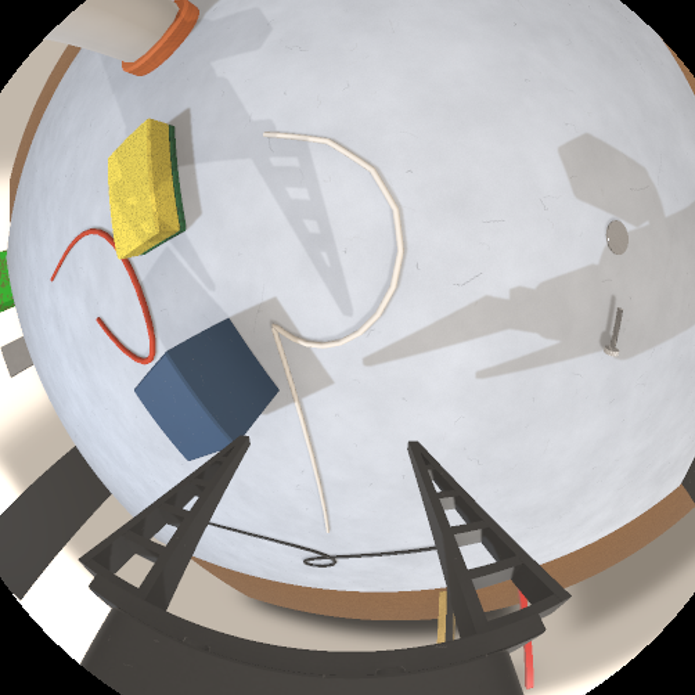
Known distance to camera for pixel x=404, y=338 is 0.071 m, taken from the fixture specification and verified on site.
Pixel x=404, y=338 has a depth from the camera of 0.071 m.
